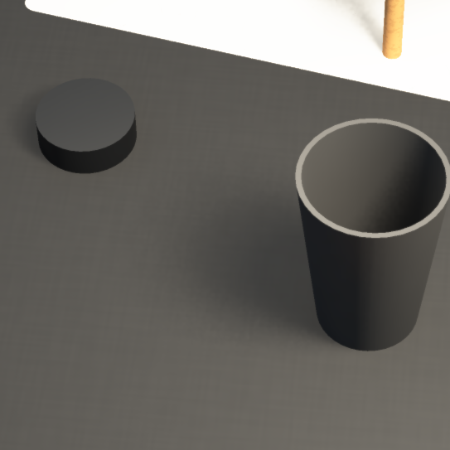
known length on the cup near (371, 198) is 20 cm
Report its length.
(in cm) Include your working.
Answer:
Actual span ~ 20.0 cm, as given
There's nothing to calculate: the length is 20.0 cm.
